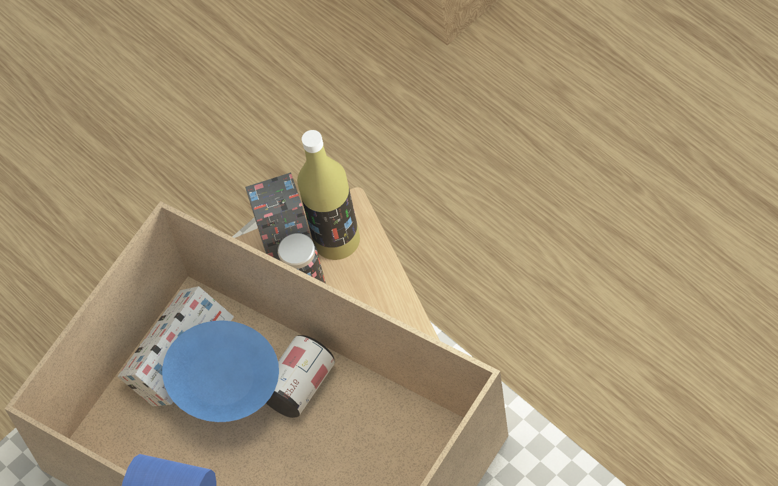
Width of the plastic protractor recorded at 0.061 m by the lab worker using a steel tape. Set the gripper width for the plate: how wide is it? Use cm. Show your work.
Distance from the camera ≈ 316.6 cm
Endpoints: (162, 371), (278, 371)
Apparent size = 278 − 162 = 116 px
Focal length ≈ 2080 px
True size = distance from the camera × apparent size ÷ focal length = 316.6 × 116 ÷ 2080 = 17.7 cm
